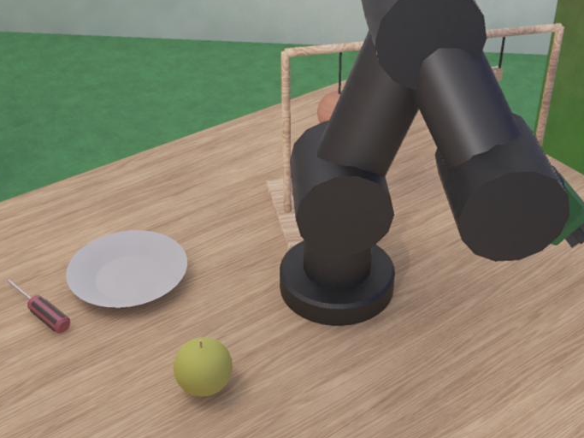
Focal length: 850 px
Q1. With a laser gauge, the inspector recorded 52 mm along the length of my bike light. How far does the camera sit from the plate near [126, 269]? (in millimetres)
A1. About 1095 mm

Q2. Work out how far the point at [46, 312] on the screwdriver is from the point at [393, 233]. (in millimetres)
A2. About 458 mm

